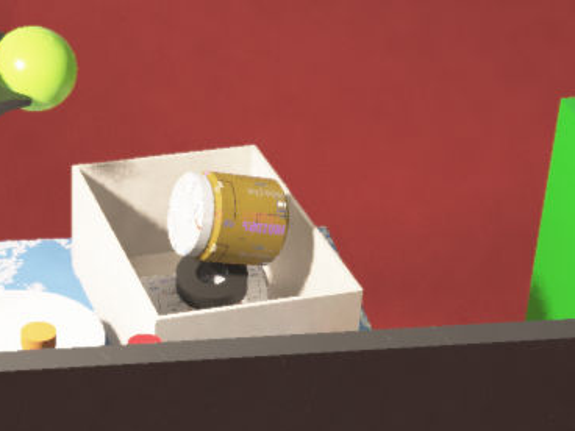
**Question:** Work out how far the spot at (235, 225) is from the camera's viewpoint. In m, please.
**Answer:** 1.6 m.

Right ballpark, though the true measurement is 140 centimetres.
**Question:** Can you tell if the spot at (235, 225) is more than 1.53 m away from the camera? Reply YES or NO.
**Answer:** NO.

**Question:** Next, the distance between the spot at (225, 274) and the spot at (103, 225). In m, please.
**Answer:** 0.12 m.

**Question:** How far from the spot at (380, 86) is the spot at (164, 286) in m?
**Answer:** 2.32 m.

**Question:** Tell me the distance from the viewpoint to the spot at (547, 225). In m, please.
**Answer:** 1.71 m.

